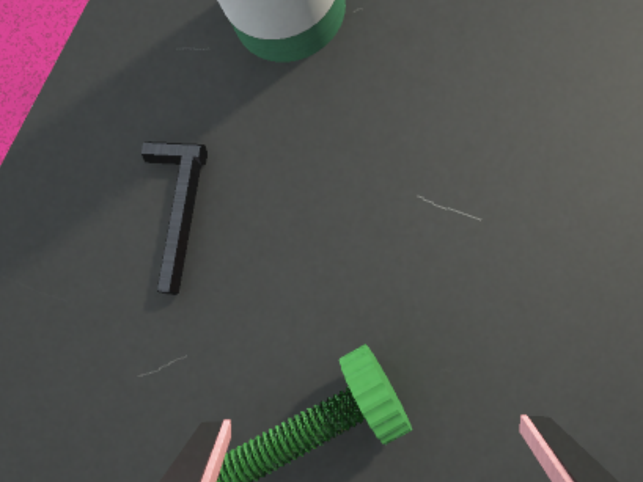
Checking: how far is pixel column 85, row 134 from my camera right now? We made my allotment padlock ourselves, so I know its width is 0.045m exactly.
0.233m
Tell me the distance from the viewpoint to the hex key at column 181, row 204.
0.209m
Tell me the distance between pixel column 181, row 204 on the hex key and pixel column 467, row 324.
0.108m
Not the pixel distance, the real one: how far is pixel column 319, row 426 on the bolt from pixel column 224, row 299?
0.06m
